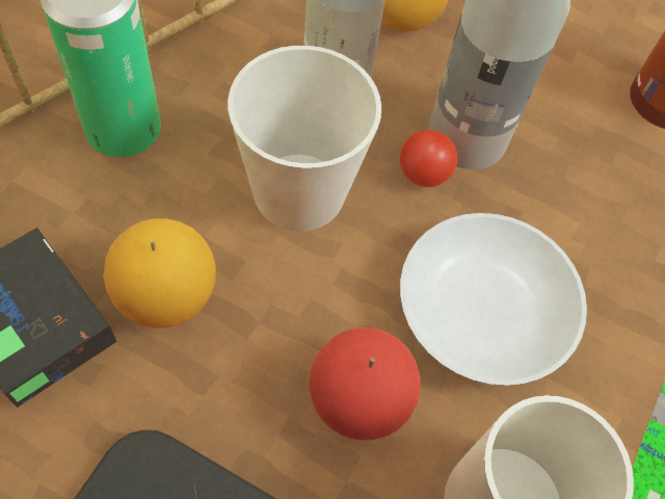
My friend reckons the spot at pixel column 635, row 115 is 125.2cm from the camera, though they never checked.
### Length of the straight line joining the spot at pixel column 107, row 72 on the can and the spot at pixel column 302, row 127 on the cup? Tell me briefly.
Looks like 13.5cm.

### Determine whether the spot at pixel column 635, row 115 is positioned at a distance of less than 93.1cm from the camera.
Yes.

